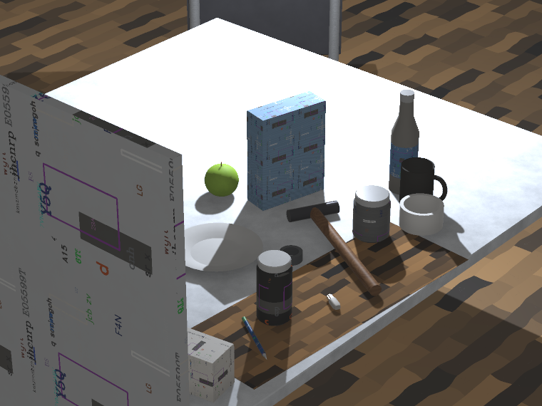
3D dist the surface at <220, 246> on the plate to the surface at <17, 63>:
2.54 m
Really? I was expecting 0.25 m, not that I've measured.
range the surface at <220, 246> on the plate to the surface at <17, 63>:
2.54 m
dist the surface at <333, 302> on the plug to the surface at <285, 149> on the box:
0.42 m
